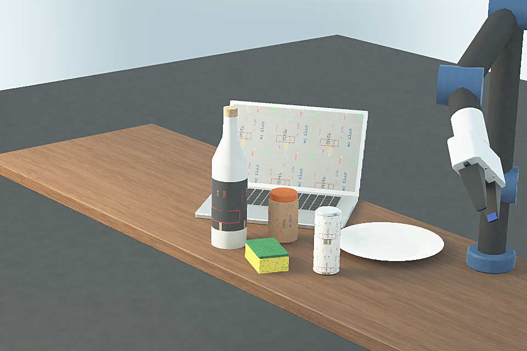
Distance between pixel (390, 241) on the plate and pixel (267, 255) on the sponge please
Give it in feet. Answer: 1.1 ft
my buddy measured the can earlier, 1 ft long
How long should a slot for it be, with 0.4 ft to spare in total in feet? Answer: 1.4 ft
